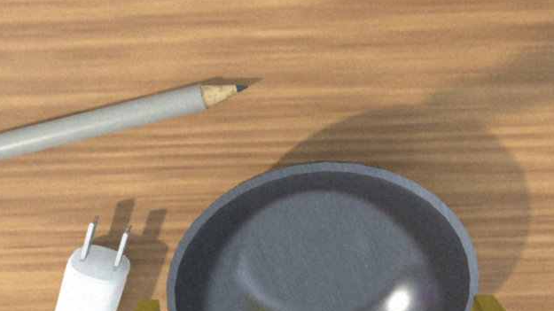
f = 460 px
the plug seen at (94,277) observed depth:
0.17 meters
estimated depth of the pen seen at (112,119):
0.16 meters
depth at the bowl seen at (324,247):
0.19 meters
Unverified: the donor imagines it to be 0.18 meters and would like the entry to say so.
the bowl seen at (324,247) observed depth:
0.19 meters
